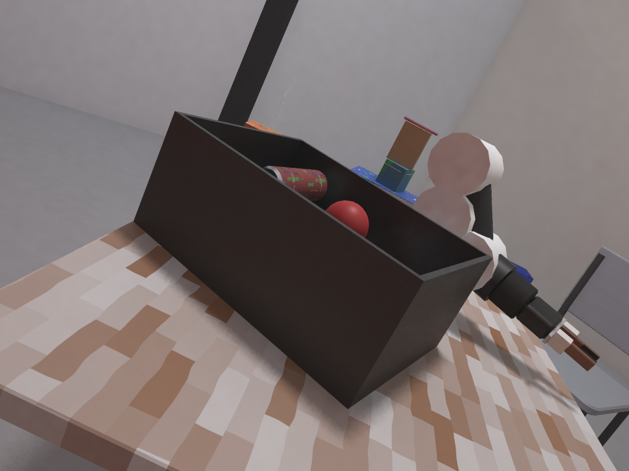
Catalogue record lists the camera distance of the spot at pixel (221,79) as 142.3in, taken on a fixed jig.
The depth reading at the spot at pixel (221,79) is 142.3in.
